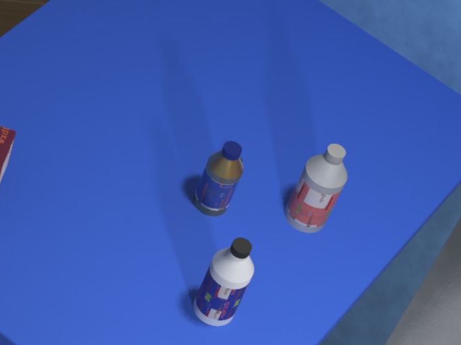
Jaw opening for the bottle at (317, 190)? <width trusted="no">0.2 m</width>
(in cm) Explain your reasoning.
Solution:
Distance from the camera ≈ 265.7 cm
Opposite edges: (299, 177), (337, 196)
Size in the image = sqrt((337 - 299)^2 + (196 - 177)^2) = 42 px
Focal length ≈ 1660 px
Physical size = distance from the camera * size in the image / focal length = 265.7 * 42 / 1660 = 6.7 cm
